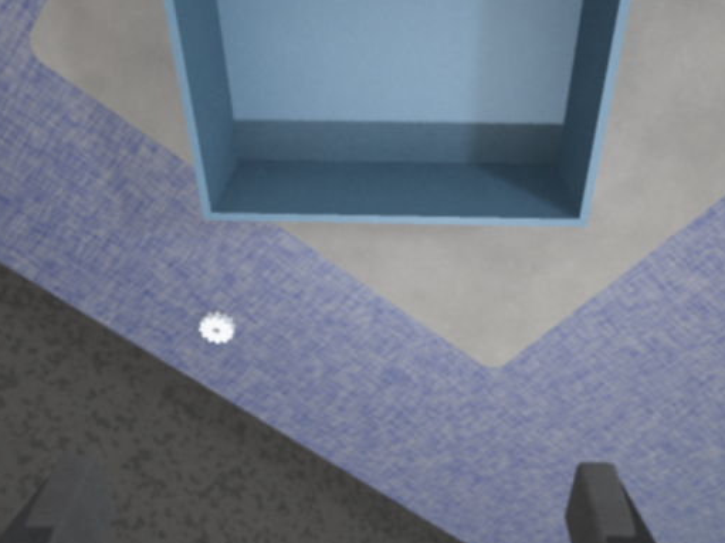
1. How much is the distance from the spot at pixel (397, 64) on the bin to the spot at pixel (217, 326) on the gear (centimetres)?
Between the spot at pixel (397, 64) on the bin and the spot at pixel (217, 326) on the gear, the distance is 24.5 cm.
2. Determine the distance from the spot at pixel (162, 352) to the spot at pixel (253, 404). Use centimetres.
A straight line from the spot at pixel (162, 352) to the spot at pixel (253, 404) would be 8.9 cm long.
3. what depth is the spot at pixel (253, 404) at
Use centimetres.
The spot at pixel (253, 404) has a depth from the camera of 56.6 cm.
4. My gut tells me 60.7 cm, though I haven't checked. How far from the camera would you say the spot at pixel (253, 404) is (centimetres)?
Relative to the camera, the spot at pixel (253, 404) sits at a depth of 56.6 cm.
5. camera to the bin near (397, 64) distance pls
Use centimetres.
Along the camera's viewing axis, the bin near (397, 64) is 38.5 cm out.
